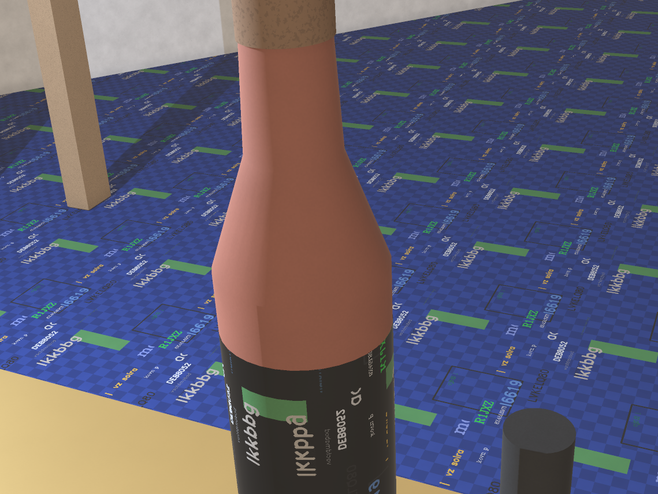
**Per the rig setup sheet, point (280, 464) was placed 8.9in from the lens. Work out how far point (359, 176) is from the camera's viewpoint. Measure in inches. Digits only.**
70.2

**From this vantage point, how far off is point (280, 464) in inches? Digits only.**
8.9

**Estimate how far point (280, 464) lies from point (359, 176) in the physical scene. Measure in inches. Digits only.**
61.8

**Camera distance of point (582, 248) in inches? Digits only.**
58.4

